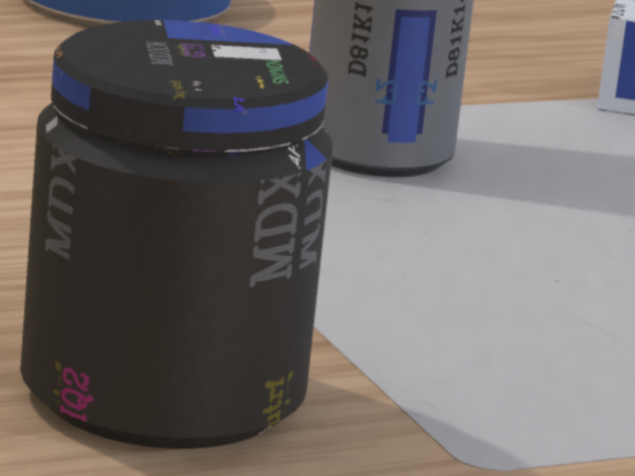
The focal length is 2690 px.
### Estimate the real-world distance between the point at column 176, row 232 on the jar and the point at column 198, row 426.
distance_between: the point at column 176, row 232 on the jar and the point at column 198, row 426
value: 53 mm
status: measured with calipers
I get 53 mm.

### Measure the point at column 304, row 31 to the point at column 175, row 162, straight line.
405 mm

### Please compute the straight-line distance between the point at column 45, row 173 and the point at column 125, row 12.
Straight line: 356 mm.

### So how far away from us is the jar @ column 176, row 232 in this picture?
The depth is 660 mm.

